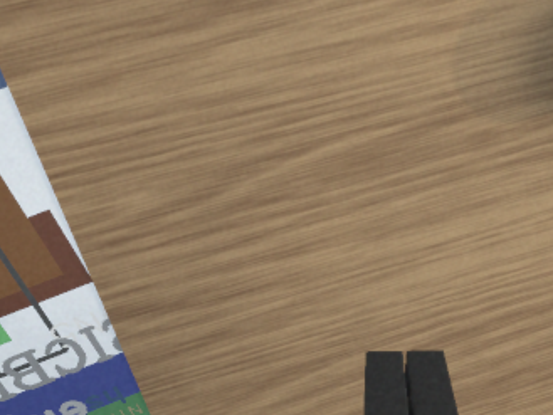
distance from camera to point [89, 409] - 19.3 cm.
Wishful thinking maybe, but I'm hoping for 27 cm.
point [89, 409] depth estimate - 19.3 cm.
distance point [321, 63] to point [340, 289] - 6.8 cm.
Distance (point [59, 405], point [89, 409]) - 0.8 cm.
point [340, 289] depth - 18.6 cm.
